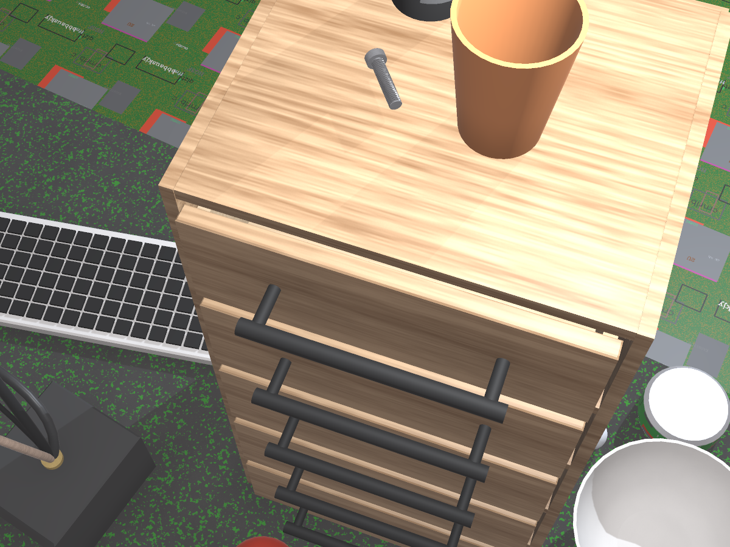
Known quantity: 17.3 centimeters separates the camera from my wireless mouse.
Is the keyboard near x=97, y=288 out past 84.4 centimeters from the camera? Yes
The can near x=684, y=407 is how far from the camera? About 102.5 centimeters
